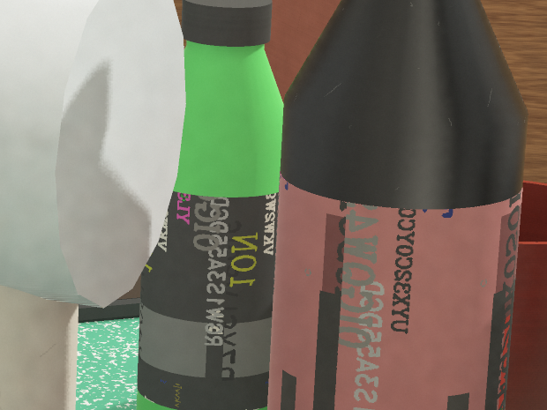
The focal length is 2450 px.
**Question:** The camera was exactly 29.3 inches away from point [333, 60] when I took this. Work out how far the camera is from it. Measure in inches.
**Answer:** 29.3 inches

